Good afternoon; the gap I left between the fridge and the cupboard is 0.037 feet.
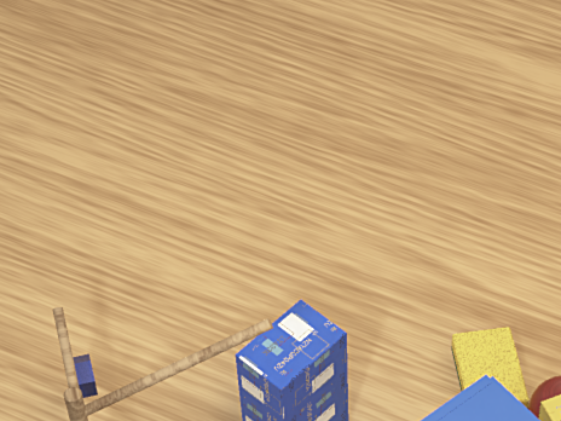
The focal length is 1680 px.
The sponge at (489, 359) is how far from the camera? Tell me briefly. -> About 6 feet from the camera.
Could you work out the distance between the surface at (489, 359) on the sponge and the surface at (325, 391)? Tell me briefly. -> Estimated: 0.7 feet.
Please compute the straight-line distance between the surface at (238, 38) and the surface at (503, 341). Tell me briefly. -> About 2 feet apart.
